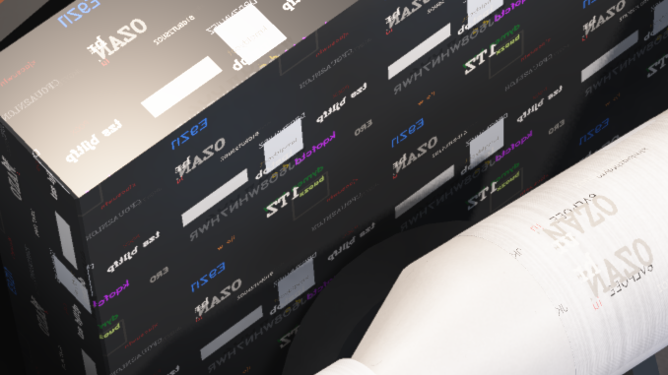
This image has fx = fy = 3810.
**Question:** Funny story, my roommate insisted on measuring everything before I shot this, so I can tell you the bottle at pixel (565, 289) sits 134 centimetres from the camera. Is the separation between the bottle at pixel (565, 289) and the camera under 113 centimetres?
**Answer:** no

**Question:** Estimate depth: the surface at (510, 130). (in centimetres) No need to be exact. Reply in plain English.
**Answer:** 150 centimetres.

